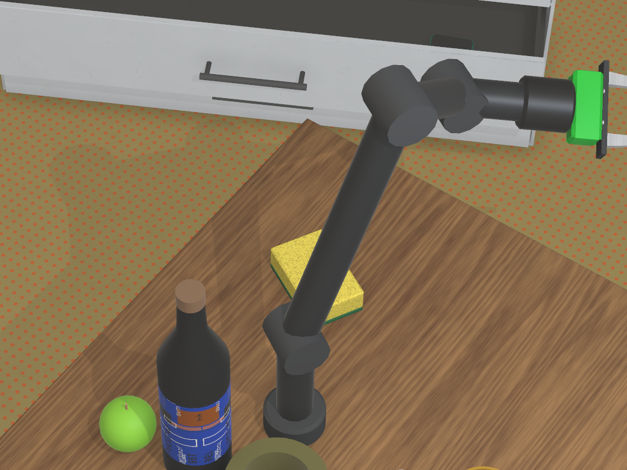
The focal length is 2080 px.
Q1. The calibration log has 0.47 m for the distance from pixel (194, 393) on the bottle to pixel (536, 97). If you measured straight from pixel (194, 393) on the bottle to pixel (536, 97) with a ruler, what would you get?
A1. 0.47 m.

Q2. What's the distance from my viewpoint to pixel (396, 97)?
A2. 1.96 m.

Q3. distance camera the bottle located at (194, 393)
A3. 2.15 m.

